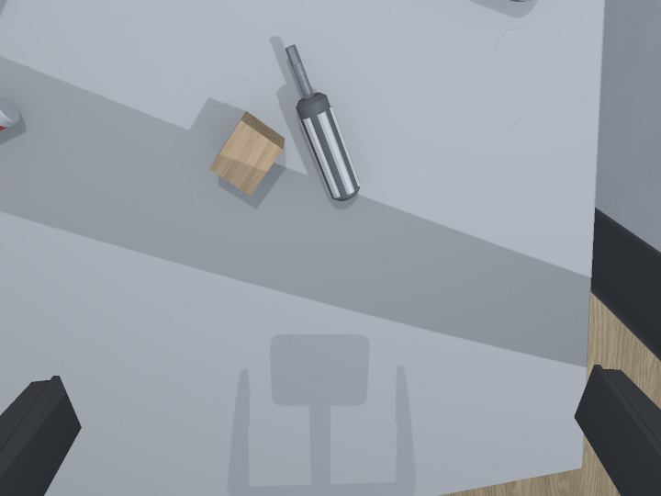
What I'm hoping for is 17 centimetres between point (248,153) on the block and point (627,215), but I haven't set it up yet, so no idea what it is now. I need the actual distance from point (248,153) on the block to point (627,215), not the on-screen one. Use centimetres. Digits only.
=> 83.5
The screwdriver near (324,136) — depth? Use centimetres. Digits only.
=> 28.6
